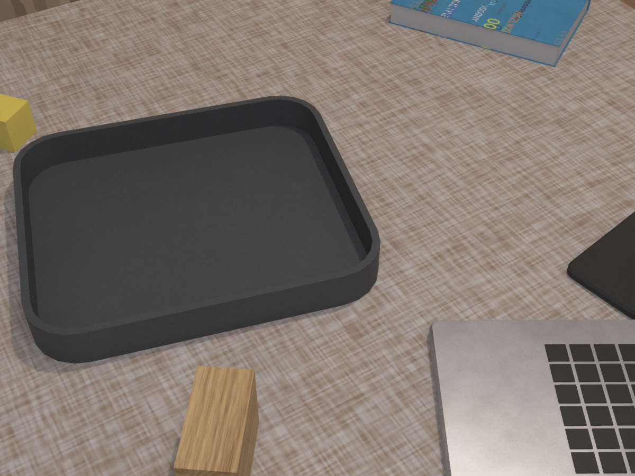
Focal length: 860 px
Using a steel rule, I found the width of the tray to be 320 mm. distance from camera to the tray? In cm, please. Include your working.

Real span = 32.0 cm (your figure)
Opposite edges: (18, 259), (354, 184)
Span in the image = √((354 - 18)² + (259 - 184)²) = 344 px
Distance from the camera = focal length × real span / span in the image = 860 × 32.0 / 344 = 80.0 cm
